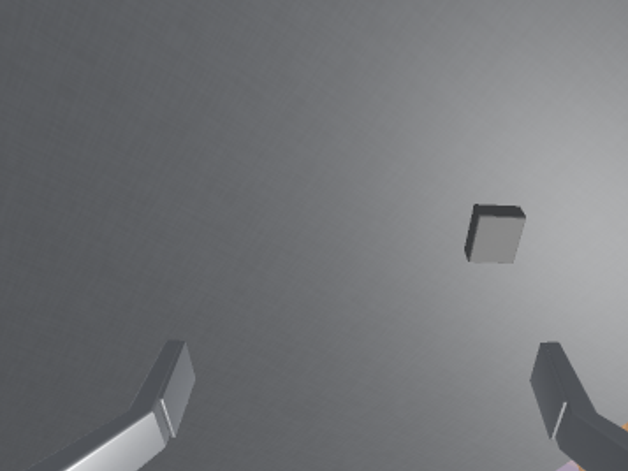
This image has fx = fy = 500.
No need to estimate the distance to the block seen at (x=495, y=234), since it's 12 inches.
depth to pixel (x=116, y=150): 11.9 inches
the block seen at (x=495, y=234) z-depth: 12 inches
